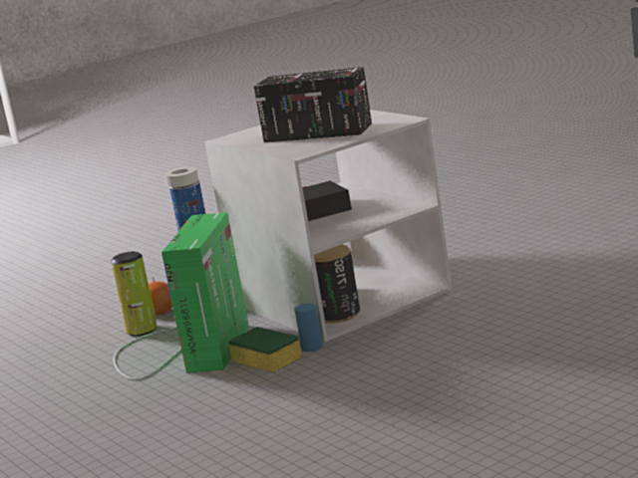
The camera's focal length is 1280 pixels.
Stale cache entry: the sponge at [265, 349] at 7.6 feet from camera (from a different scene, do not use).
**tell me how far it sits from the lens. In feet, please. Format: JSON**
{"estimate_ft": 6.2}

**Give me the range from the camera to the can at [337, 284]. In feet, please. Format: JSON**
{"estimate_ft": 6.6}

